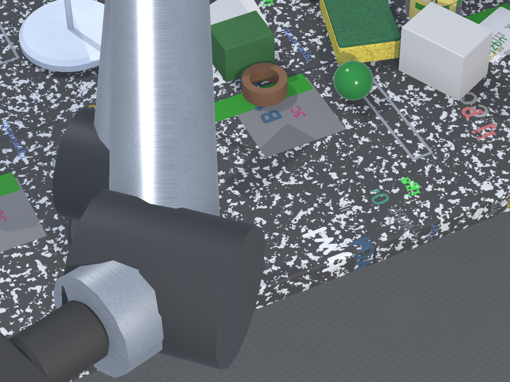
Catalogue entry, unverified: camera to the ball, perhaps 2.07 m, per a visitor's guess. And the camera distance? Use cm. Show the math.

Physical span ≈ 4.2 cm
Opposite edges: (333, 80), (373, 80)
Span in the image = 373 − 333 = 40 px
Focal length ≈ 1440 px
Depth = focal length × physical span / span in the image = 1440 × 4.2 / 40 = 151.2 cm
